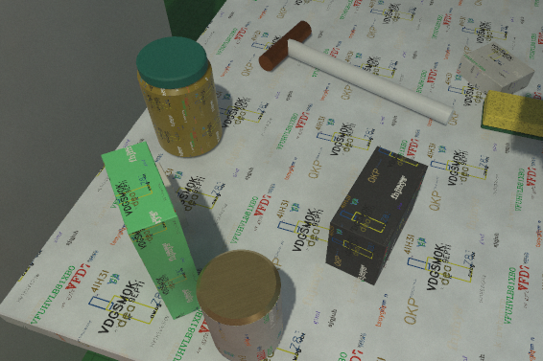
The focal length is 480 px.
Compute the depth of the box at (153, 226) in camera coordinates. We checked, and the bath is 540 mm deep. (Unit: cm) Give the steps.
True size ≈ 3.8 cm
Edge pixels: (131, 239), (178, 222)
Size in the image = √((178 − 131)² + (239 − 222)²) = 50 px
Distance from the camera = focal length × true size / size in the image = 480 × 3.8 / 50 = 36.5 cm
